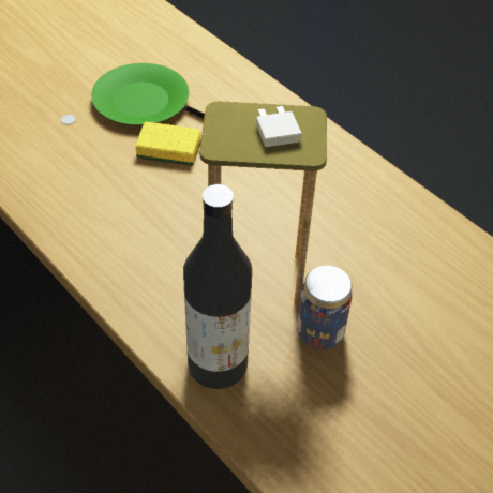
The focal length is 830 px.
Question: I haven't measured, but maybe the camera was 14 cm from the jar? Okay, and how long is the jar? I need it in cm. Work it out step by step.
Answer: Distance from the camera: about 103.3 cm
Edge pixels: (315, 348), (332, 267)
Size in pixels = sqrt((332 - 315)^2 + (348 - 267)^2) = 83 px
True size = distance from the camera * size in pixels / focal length = 103.3 * 83 / 830 = 10.3 cm
